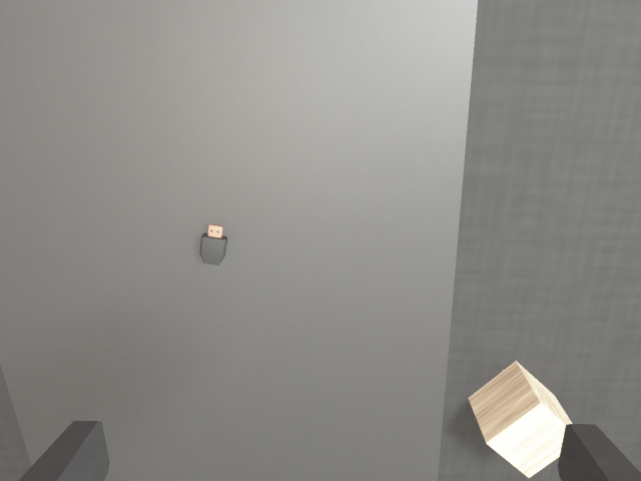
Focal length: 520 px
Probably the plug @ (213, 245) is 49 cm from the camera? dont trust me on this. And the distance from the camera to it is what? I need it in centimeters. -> 30 cm
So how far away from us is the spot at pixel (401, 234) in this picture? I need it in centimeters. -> 30.6 cm
